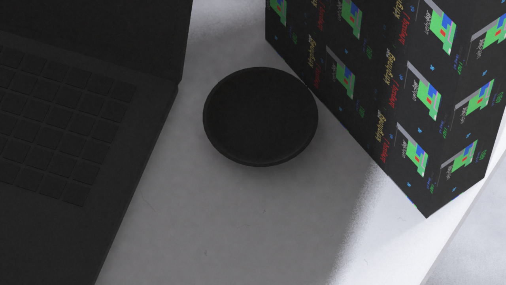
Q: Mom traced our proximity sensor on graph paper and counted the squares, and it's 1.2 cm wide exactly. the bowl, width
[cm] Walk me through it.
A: Distance from the camera ≈ 107.3 cm
Opposite edges: (202, 116), (318, 116)
Span in the image = 318 − 202 = 116 px
Focal length ≈ 1410 px
Real span = distance from the camera × span in the image ÷ focal length = 107.3 × 116 ÷ 1410 = 8.8 cm
